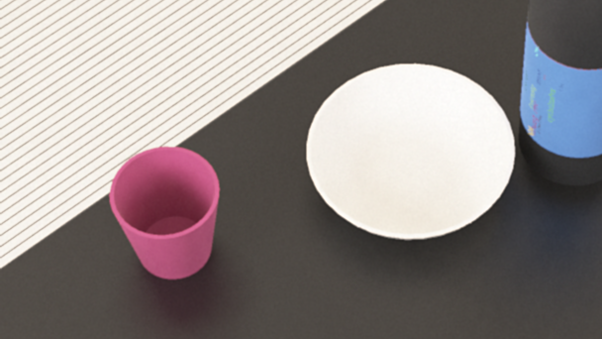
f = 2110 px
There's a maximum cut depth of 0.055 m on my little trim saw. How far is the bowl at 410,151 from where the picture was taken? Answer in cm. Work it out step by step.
Actual size ~ 15.9 cm
Edge pixels: (307, 151), (514, 151)
Size in the image = 514 - 307 = 207 px
Distance = focal length * actual size / size in the image = 2110 * 15.9 / 207 = 162.1 cm
